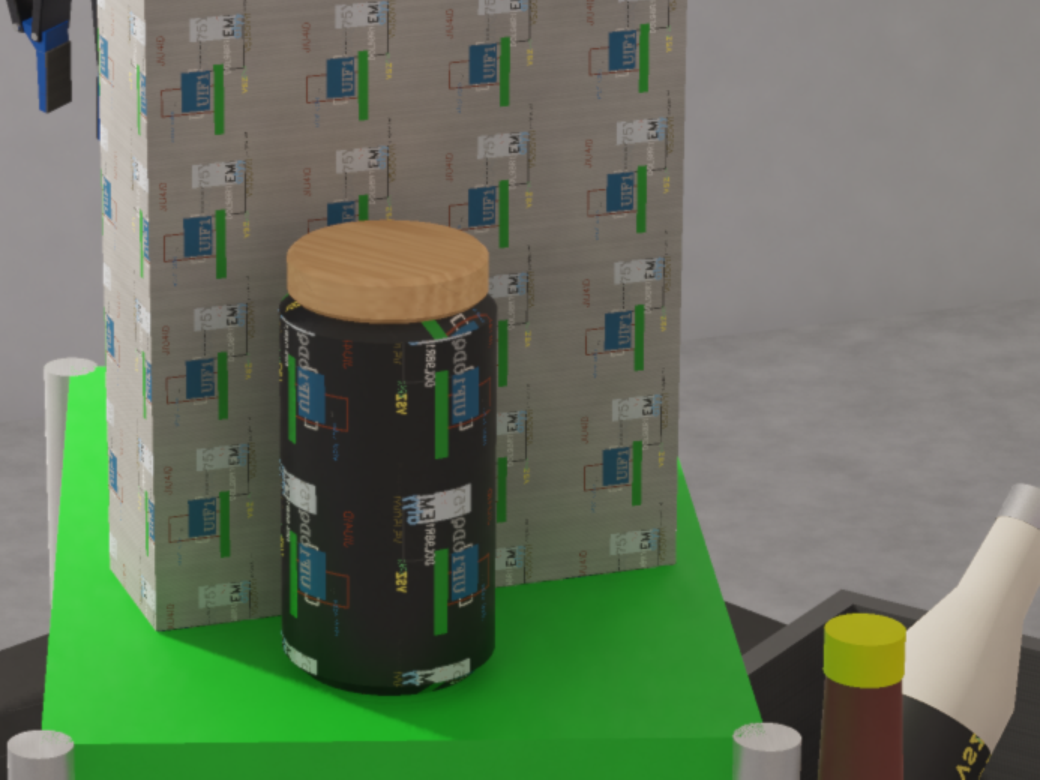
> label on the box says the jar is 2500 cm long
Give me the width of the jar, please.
about 7 cm
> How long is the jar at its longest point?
I think there's been a mix-up: it looks like 16 cm, not 2500 cm.
